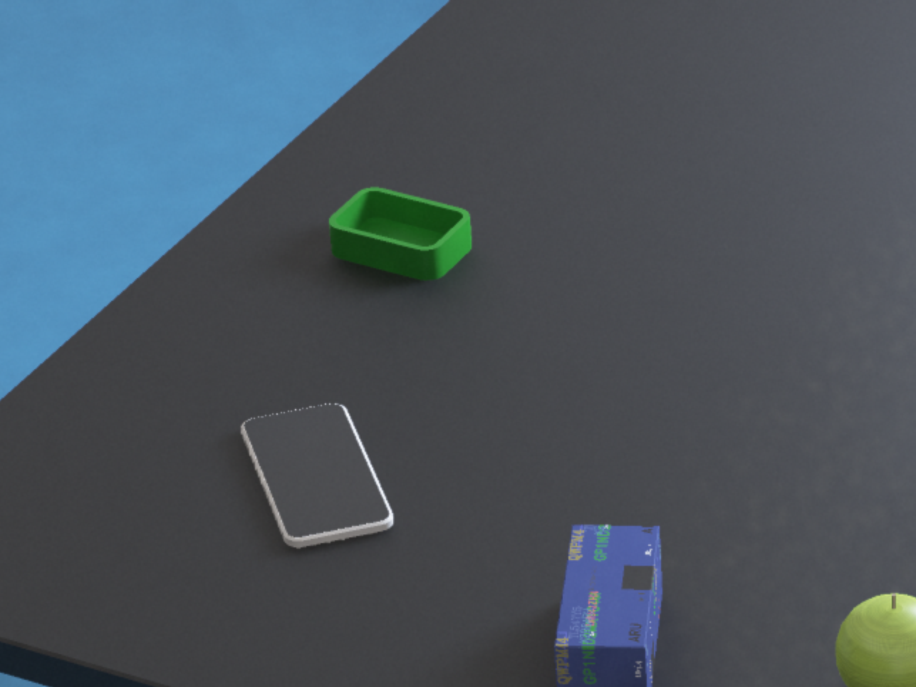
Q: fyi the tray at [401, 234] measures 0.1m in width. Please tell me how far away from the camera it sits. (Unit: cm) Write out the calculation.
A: Actual span = 10.0 cm (from the question)
Edge pixels: (333, 216), (468, 250)
Span in pixels = sqrt((468 - 333)^2 + (250 - 216)^2) = 139 px
Focal length ≈ 4020 px
Depth = focal length * actual span / span in pixels = 4020 * 10.0 / 139 = 289.2 cm
